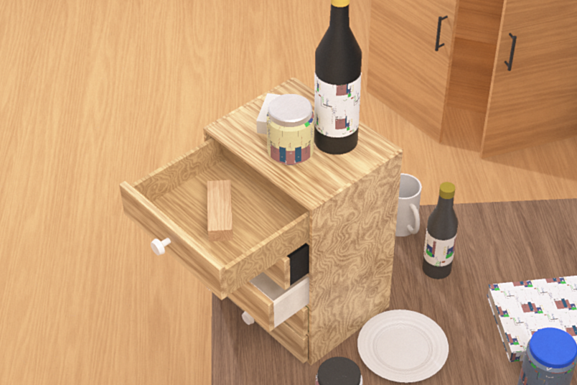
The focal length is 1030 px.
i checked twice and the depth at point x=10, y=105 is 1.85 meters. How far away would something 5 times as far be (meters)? It works out to 9.25 meters.
